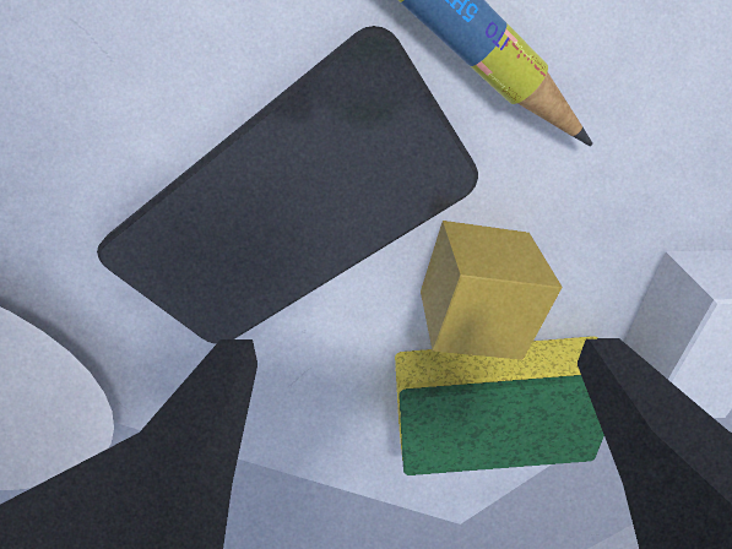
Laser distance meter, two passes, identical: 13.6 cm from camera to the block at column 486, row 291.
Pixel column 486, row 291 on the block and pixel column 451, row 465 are 10.6 cm apart.
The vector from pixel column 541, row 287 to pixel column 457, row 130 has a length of 5.4 cm.
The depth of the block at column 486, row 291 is 13.6 cm.
